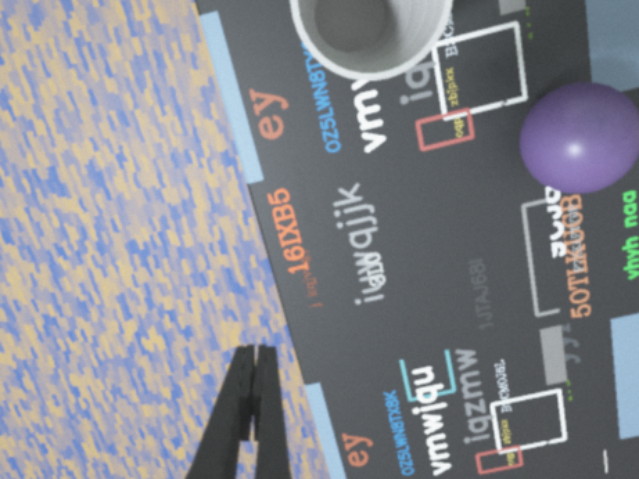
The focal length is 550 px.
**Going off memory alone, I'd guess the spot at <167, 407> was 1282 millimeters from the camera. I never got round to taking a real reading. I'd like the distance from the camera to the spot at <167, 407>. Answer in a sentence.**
The distance from the camera to the spot at <167, 407> is 1496 millimeters.

